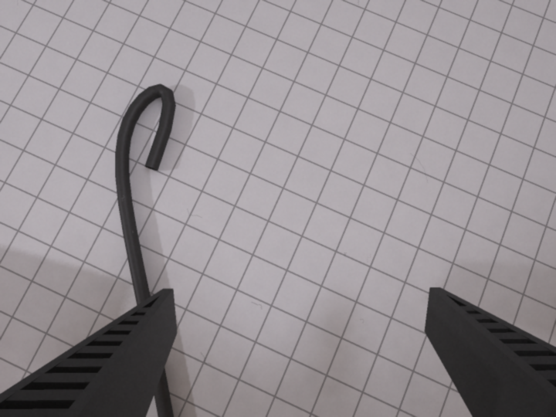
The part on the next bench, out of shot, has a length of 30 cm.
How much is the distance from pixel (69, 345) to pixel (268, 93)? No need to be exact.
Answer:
around 16 cm
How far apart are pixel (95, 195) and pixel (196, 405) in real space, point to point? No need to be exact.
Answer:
around 12 cm
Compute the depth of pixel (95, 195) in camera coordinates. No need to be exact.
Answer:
around 18 cm
